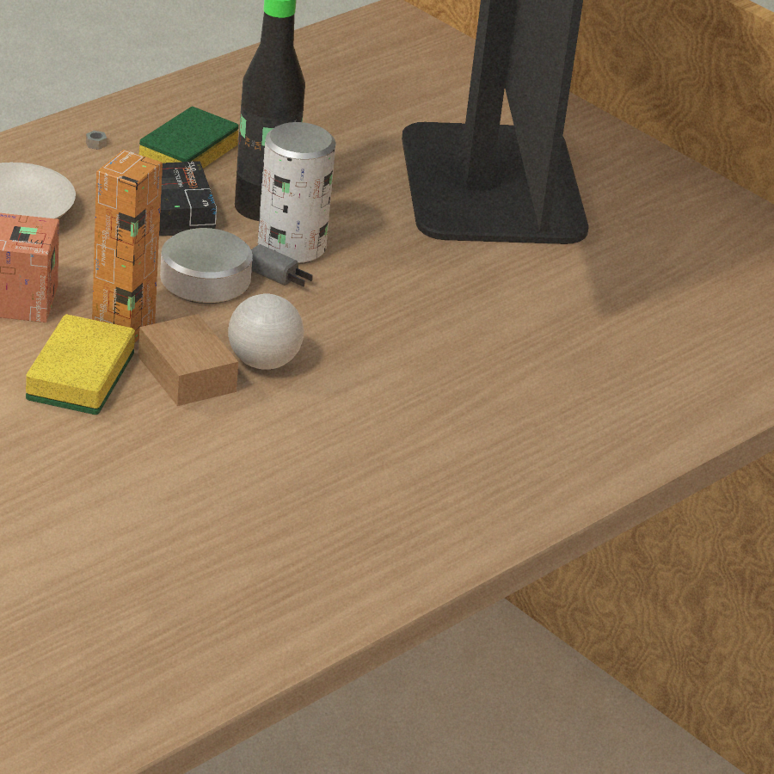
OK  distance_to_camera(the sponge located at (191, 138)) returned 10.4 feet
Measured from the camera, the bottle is 9.8 feet away.
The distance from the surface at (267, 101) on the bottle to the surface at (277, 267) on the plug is 0.7 feet.
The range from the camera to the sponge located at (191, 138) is 10.4 feet.
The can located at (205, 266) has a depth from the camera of 9.5 feet.
